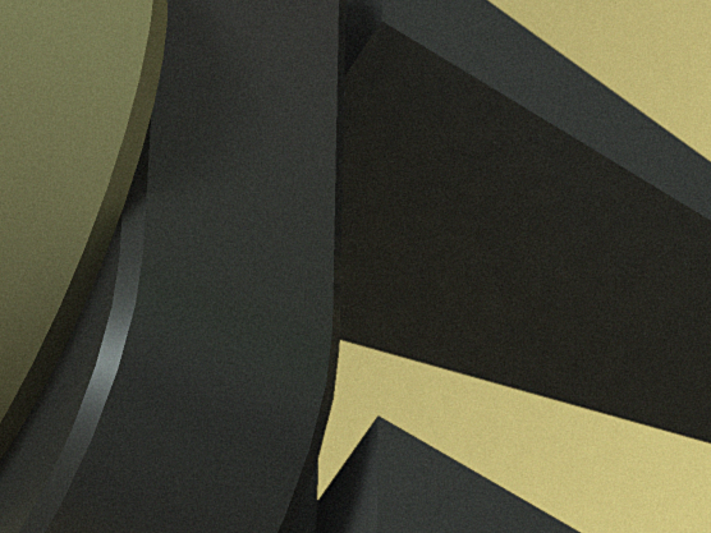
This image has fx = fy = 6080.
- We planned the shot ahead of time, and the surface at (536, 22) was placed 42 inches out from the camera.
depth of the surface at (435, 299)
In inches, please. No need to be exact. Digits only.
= 33
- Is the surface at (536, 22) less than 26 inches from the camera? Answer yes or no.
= No.
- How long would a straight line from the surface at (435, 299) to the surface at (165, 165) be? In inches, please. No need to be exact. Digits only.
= 4
